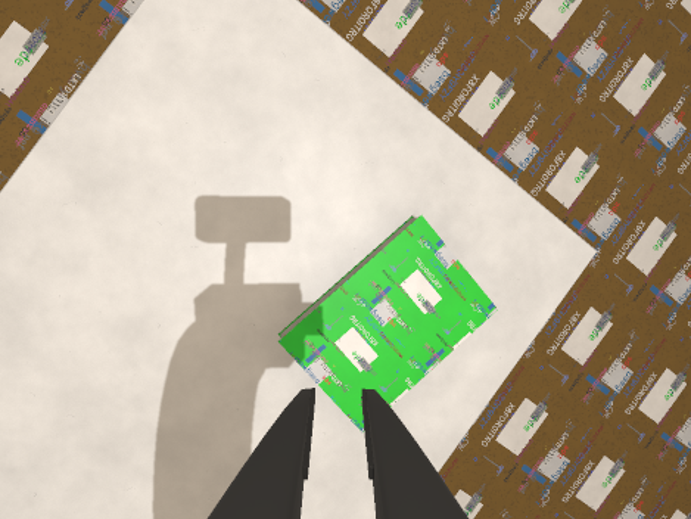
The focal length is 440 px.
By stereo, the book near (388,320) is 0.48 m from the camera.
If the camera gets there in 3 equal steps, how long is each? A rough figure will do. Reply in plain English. That would be 0.16 m.
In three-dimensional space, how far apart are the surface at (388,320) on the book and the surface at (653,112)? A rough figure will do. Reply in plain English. It comes to 1.36 m.
